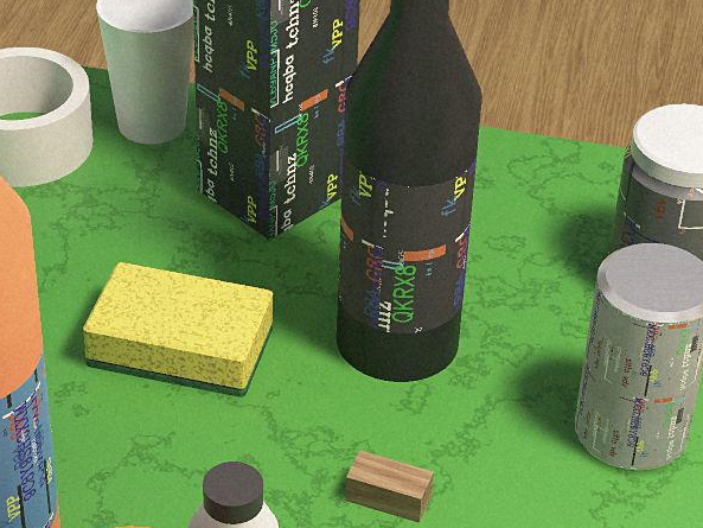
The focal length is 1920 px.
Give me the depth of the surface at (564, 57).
3118 mm.

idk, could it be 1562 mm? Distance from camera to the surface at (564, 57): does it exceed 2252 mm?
Yep.

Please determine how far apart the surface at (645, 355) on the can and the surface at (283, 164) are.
293 mm.

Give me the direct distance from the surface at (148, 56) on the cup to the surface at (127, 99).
45 mm.

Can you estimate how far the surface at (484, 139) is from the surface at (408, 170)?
303 mm.

